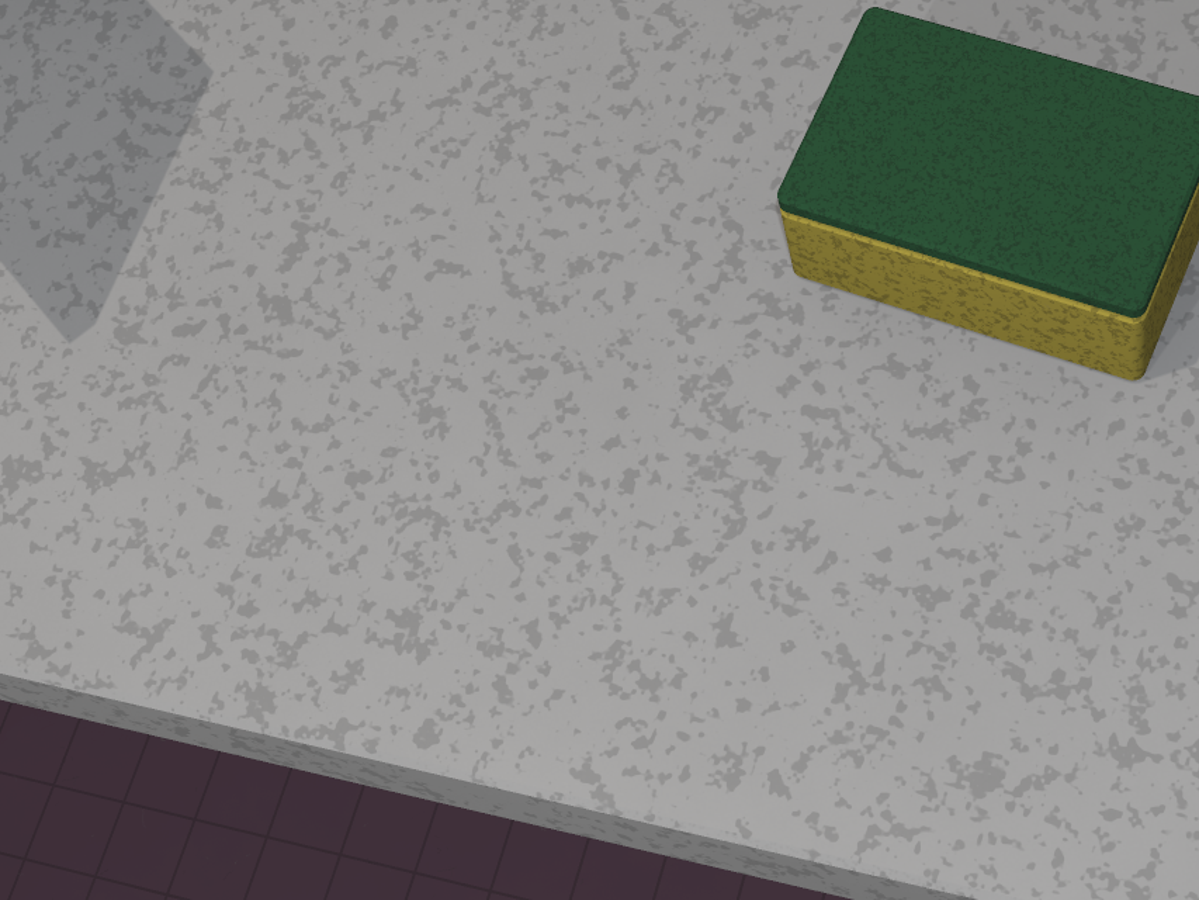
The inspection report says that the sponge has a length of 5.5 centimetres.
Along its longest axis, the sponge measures 5.5 centimetres.
